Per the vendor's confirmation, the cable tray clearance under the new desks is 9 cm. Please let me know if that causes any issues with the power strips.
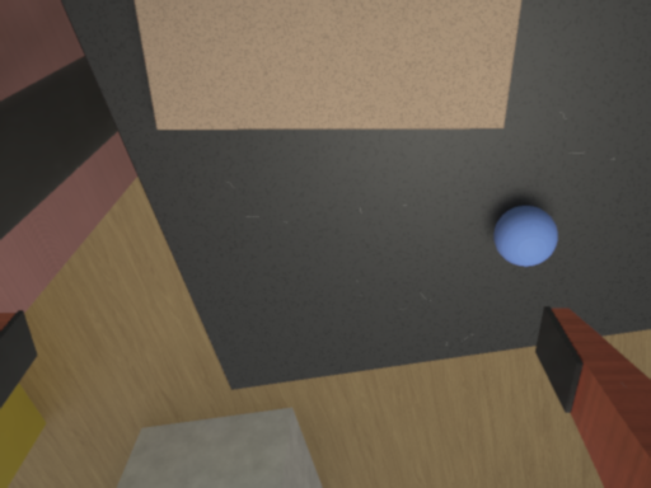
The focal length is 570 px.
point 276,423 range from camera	179 cm.
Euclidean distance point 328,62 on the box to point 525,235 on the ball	17 cm.
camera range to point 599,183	41 cm.
